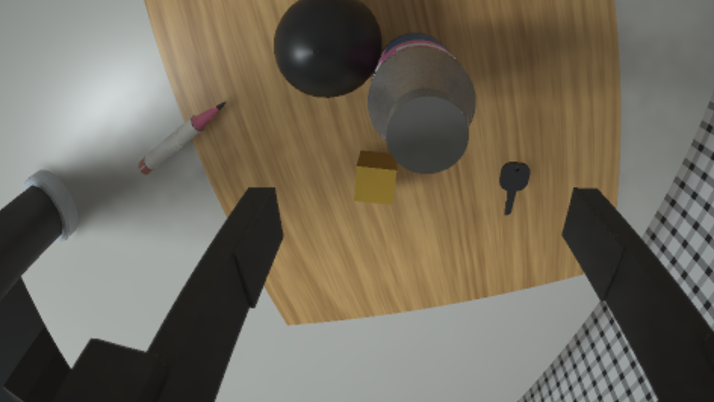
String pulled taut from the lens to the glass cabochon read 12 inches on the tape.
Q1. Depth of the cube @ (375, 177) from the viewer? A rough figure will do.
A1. 11 inches

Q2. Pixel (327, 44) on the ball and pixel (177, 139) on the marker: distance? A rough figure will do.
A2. 7 inches

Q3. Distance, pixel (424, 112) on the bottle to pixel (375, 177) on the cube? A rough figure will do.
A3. 6 inches

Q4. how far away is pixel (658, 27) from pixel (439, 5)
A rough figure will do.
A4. 7 inches

